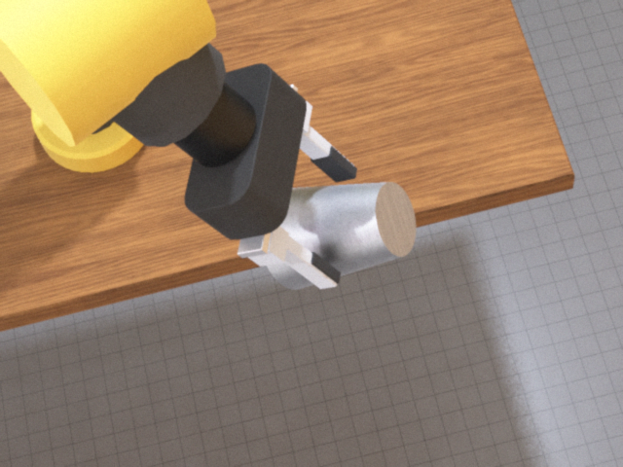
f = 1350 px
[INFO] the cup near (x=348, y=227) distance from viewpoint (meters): 0.83
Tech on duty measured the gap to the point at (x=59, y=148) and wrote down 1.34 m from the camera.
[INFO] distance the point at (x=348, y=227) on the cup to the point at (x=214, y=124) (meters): 0.13
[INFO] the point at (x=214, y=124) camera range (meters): 0.77
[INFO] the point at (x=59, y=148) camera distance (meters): 1.34
